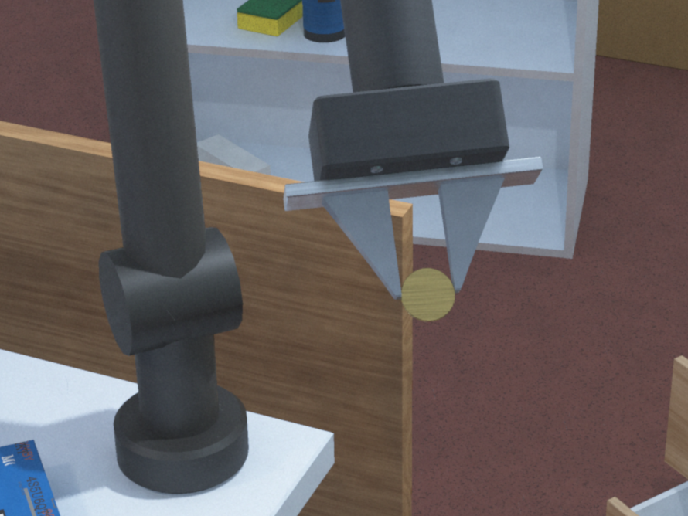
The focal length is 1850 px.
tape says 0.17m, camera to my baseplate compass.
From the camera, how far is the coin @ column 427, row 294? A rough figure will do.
It's about 0.78m away.
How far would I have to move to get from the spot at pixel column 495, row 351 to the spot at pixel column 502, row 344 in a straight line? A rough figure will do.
Around 0.02m.
